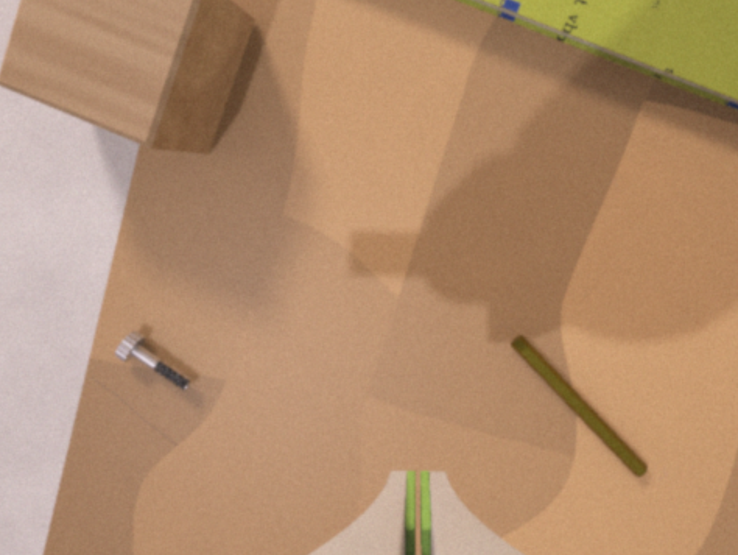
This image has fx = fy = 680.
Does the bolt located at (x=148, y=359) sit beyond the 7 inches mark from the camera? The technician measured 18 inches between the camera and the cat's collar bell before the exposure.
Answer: yes
